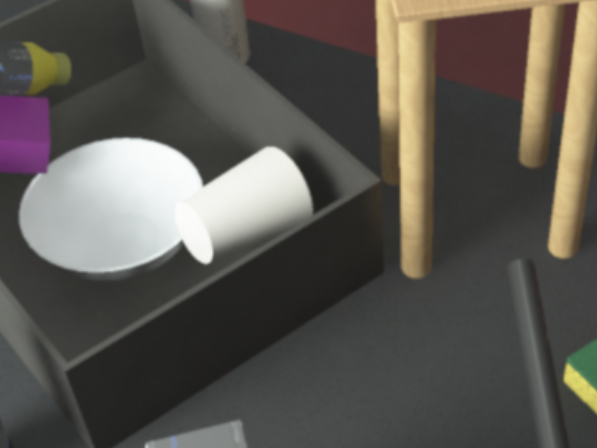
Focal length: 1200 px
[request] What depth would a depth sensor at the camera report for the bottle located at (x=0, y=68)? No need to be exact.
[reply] 1.1 metres
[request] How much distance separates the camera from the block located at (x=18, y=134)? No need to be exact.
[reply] 1.09 metres
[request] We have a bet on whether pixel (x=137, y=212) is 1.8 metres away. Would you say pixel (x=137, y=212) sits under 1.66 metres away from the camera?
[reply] yes
